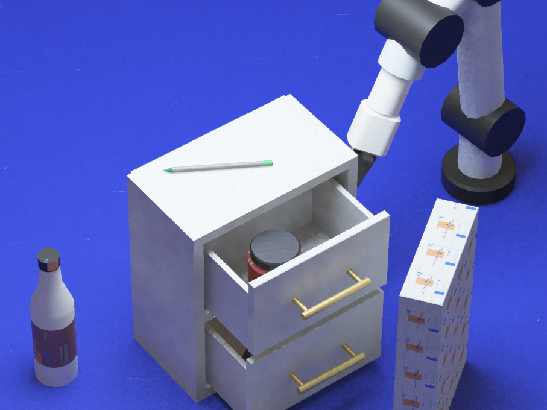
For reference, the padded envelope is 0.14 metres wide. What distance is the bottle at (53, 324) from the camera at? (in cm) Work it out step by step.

True size ≈ 5.9 cm
Endpoints: (31, 318), (74, 315)
Apparent size = √((74 − 31)² + (318 − 315)²) = 43 px
Focal length ≈ 2750 px
Depth = focal length × true size ÷ apparent size = 2750 × 5.9 ÷ 43 = 377.3 cm
